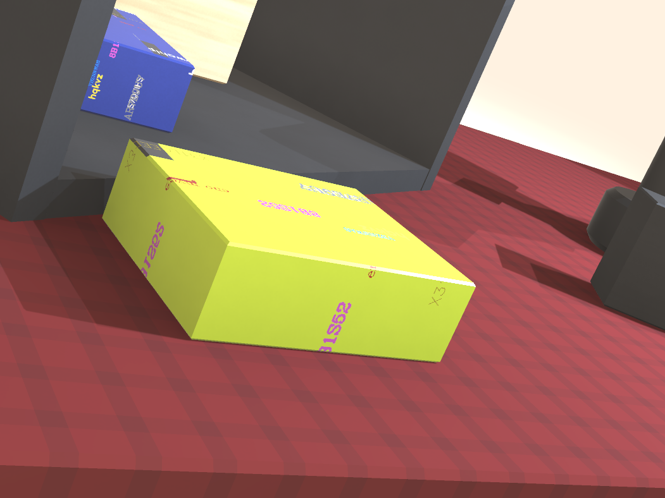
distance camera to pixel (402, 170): 50.5 cm
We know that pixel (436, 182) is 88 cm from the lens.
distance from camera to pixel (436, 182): 88 cm
